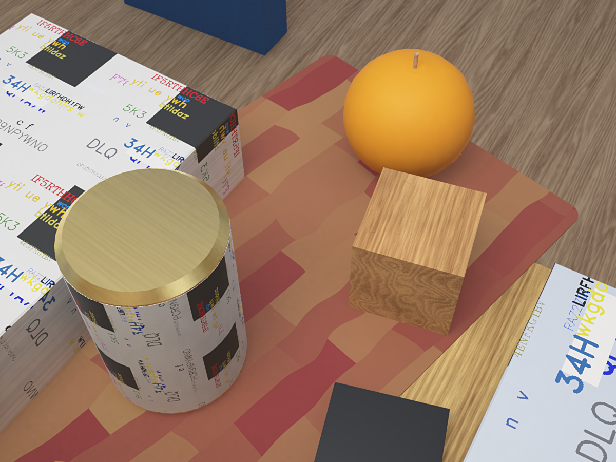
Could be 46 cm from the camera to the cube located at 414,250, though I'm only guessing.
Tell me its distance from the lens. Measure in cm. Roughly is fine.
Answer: The camera is 37 cm from the cube located at 414,250.
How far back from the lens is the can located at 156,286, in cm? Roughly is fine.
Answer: Its depth is about 29 cm.
